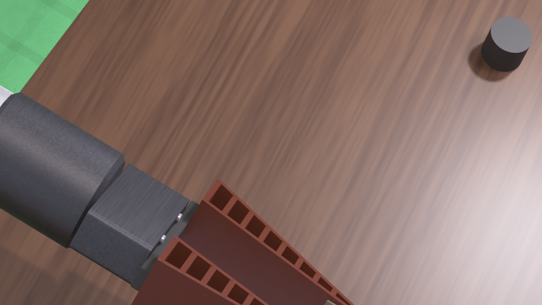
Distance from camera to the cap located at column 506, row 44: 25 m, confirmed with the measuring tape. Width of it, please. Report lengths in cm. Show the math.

25 m can't be right, so I'll go by the picture.
Distance from the camera ~ 172.9 cm
Endpoints: (488, 34), (525, 54)
Size in pixels = sqrt((525 - 488)**2 + (54 - 34)**2) = 42 px
Focal length ~ 2680 px
Physical size = distance from the camera * size in pixels / focal length = 172.9 * 42 / 2680 = 2.7 cm
